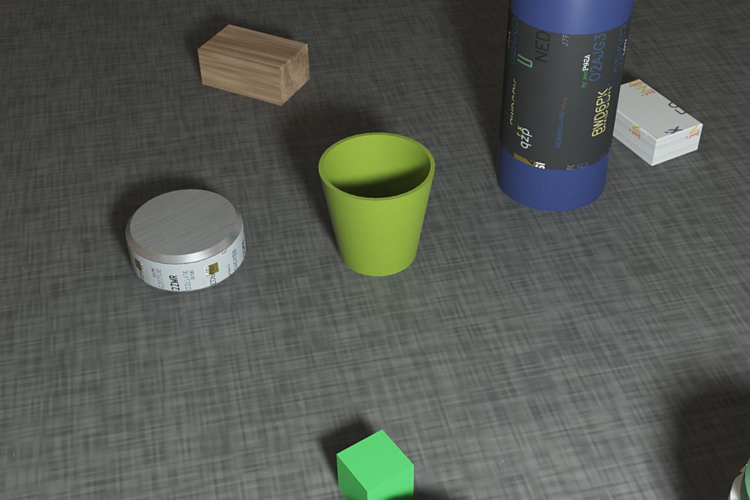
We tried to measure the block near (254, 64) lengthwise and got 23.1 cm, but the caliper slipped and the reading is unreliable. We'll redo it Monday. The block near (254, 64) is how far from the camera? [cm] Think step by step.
Actual size ≈ 10.3 cm
Endpoints: (198, 51), (309, 78)
Size in the image = sqrt((309 - 198)^2 + (78 - 51)^2) = 114 px
Focal length ≈ 1050 px
Depth = focal length * actual size / size in the image = 1050 * 10.3 / 114 = 94.9 cm
